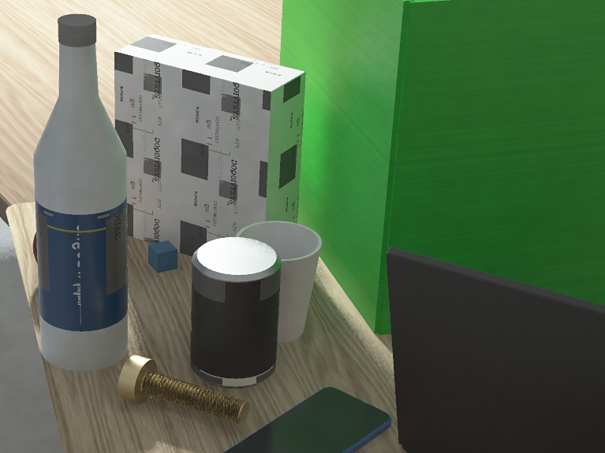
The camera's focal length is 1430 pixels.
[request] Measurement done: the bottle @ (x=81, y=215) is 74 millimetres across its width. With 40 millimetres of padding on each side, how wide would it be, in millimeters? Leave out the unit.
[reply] 154
